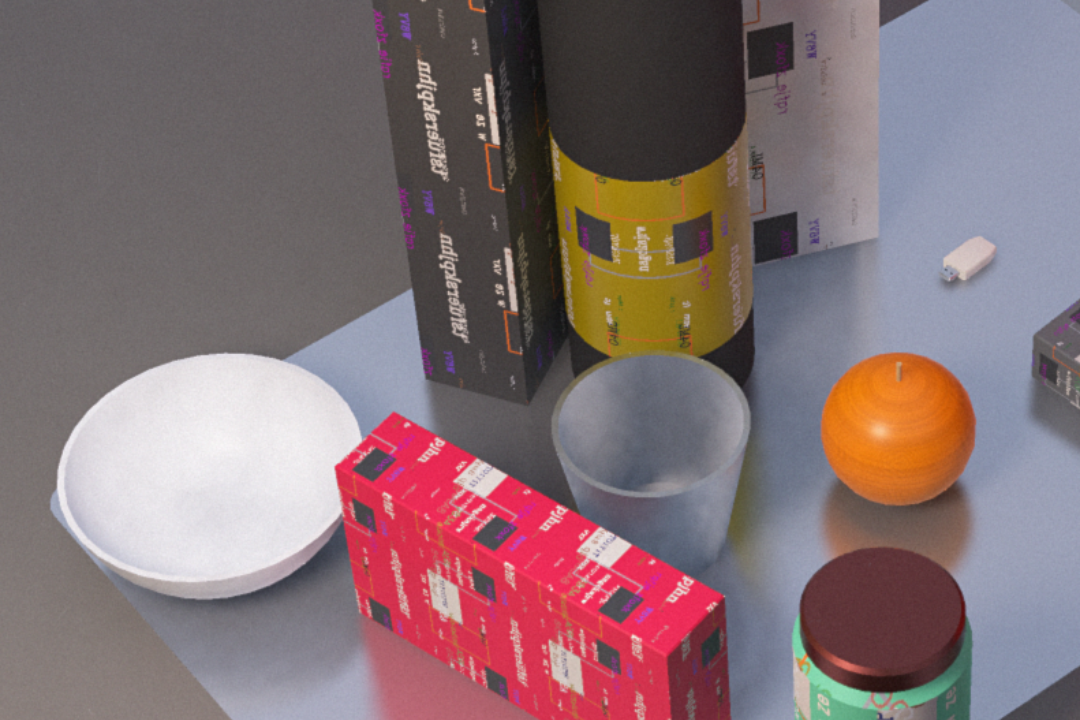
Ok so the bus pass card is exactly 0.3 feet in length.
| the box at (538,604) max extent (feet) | 0.6 |
